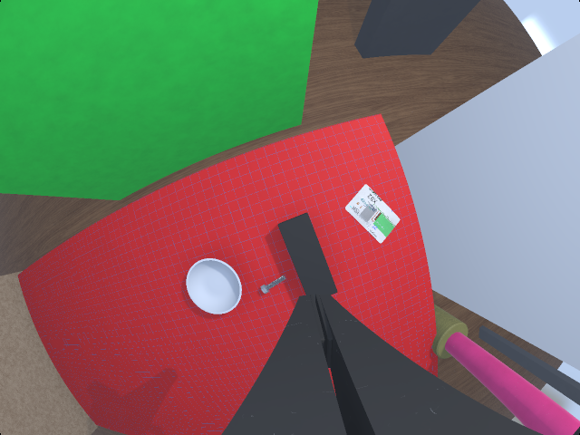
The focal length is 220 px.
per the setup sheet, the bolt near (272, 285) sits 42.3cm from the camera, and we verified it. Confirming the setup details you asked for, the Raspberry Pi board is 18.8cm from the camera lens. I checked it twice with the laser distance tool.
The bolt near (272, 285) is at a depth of 42.3cm.
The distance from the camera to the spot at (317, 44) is 143.5cm.
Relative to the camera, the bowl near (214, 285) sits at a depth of 42.9cm.
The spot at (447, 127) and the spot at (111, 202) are 222.5cm apart.
